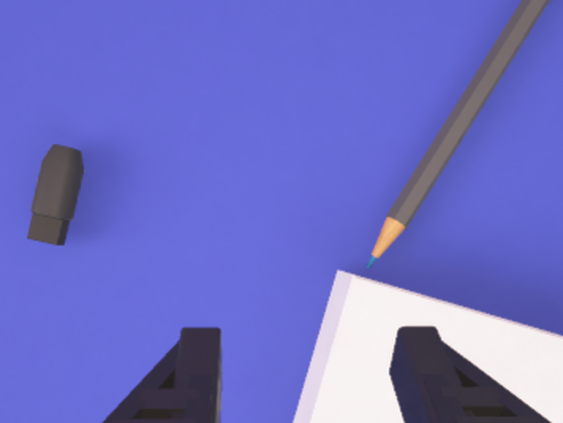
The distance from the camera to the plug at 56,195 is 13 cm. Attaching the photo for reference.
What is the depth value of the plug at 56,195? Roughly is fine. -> 13 cm
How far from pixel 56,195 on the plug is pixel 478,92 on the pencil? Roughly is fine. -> 11 cm
